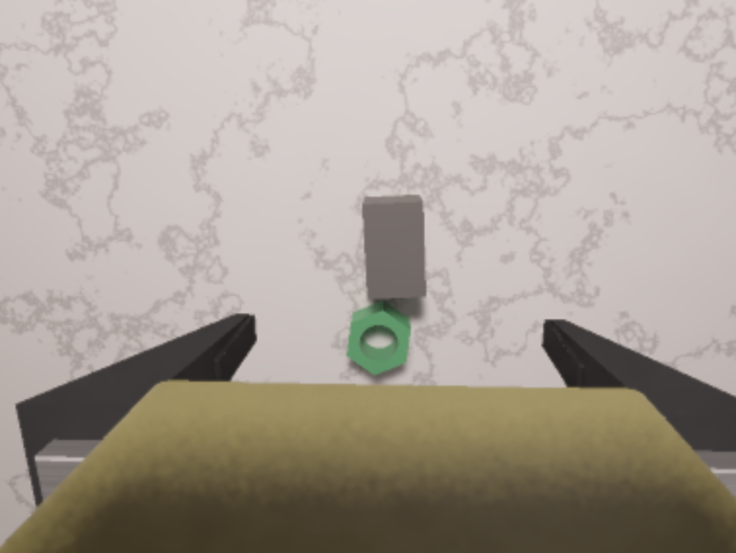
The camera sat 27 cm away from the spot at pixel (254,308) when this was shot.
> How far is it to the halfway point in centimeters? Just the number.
13.5
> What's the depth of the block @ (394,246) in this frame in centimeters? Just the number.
22.6
